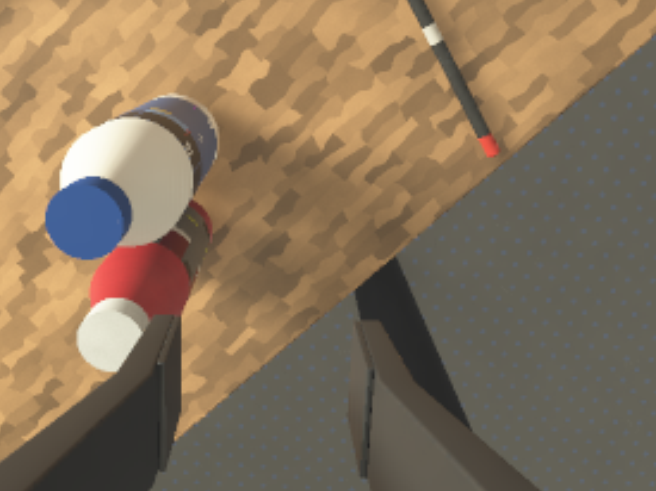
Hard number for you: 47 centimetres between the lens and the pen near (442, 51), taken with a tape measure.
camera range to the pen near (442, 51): 47 centimetres.
